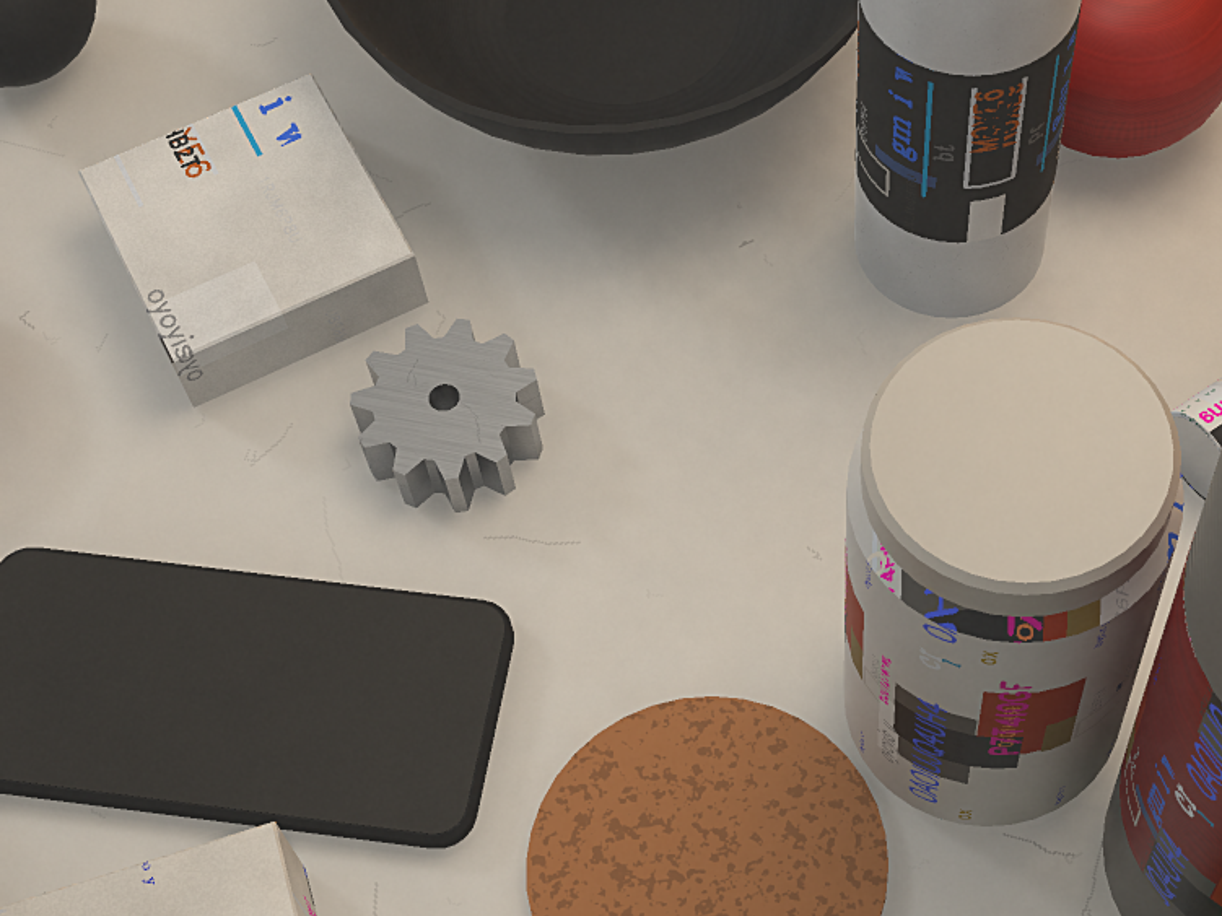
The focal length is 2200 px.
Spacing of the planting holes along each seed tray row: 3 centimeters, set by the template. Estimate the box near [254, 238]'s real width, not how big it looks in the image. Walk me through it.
Distance from the camera ≈ 66.8 cm
Edges: (137, 288), (373, 183)
Span in pixels = √((373 − 137)² + (288 − 183)²) = 258 px
True span = distance from the camera × span in pixels / focal length = 66.8 × 258 / 2200 = 7.8 cm
